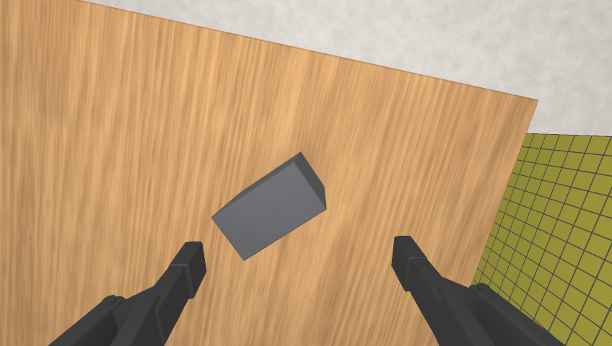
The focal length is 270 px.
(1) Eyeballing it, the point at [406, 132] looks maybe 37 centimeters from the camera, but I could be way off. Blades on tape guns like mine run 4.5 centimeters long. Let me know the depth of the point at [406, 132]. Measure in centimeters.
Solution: 29.6 centimeters
